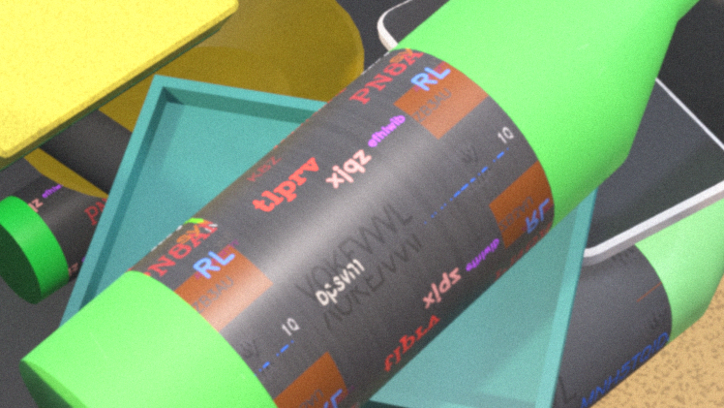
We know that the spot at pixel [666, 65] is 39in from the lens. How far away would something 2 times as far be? 78in
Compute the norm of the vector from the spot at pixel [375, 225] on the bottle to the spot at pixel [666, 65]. approx. 16.4in
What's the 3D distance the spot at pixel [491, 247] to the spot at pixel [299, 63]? approx. 13.9in
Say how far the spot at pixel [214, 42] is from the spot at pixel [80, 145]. approx. 8.5in
